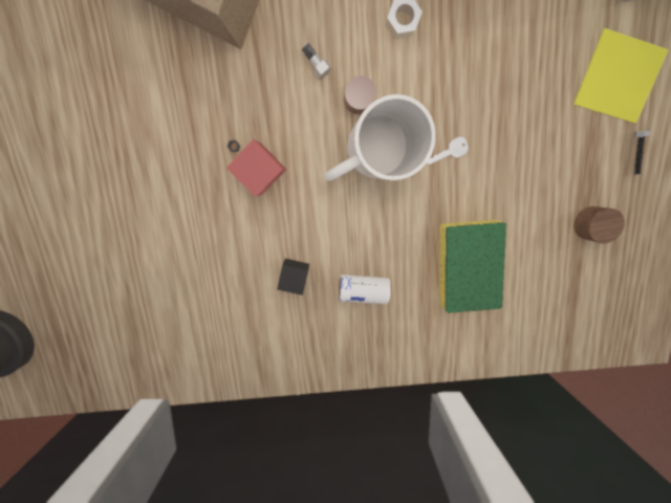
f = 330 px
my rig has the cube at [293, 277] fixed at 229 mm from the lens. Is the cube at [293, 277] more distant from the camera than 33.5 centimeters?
Nope
